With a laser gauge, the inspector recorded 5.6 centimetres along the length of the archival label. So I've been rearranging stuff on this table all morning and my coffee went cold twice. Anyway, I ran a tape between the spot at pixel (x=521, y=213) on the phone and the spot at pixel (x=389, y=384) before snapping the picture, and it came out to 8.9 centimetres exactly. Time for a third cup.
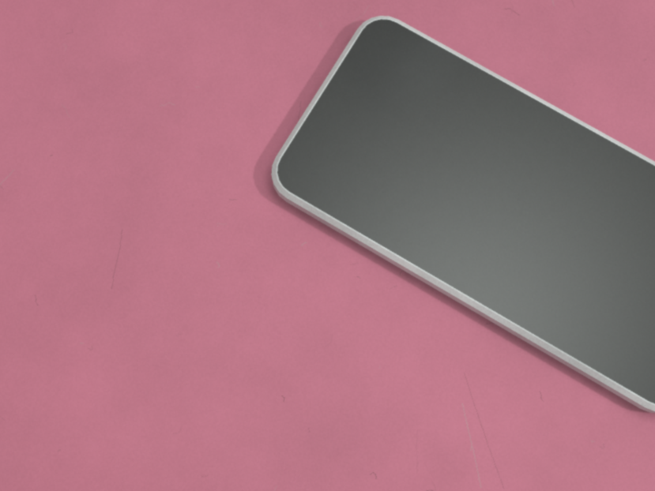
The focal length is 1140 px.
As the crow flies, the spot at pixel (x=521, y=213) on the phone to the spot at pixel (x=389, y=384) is 8.9 centimetres.
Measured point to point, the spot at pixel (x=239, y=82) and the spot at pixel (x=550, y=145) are 13.6 centimetres apart.
